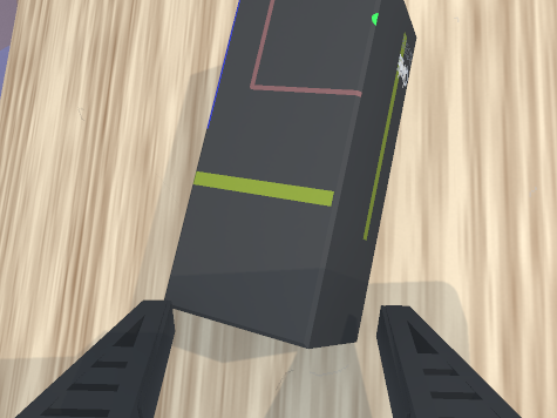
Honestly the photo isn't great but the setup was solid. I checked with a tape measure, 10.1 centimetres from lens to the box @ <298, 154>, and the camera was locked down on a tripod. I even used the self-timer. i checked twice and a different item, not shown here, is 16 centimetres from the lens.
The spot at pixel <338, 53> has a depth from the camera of 10.2 centimetres.
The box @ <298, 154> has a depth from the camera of 10.1 centimetres.
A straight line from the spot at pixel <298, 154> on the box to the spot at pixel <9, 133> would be 13.7 centimetres long.
